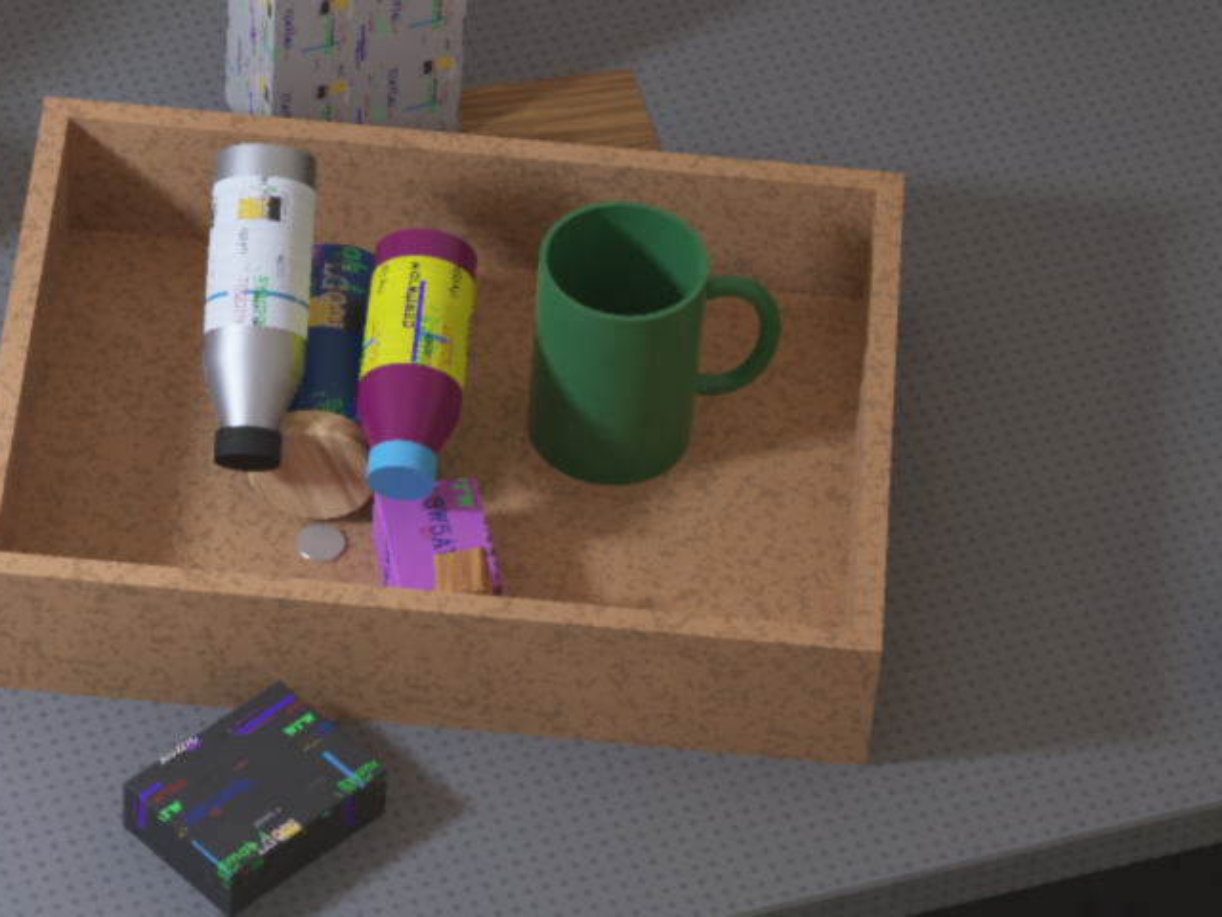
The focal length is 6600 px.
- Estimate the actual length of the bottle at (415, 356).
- 0.4 ft.
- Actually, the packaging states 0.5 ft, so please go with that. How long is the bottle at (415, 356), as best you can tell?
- 0.5 ft.
